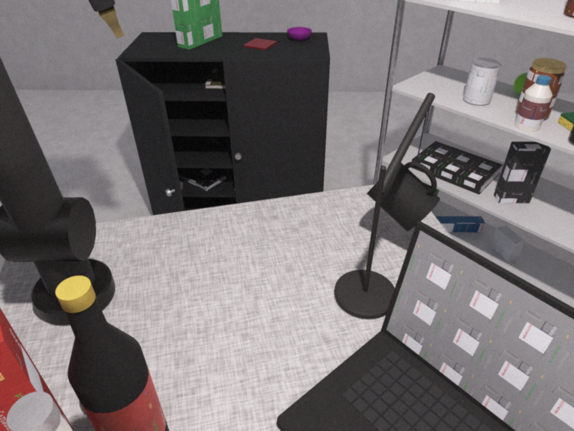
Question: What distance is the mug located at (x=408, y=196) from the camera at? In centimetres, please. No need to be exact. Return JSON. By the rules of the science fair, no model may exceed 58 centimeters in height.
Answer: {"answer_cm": 81}

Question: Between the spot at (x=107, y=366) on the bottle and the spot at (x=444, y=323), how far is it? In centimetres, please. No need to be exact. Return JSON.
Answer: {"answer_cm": 44}

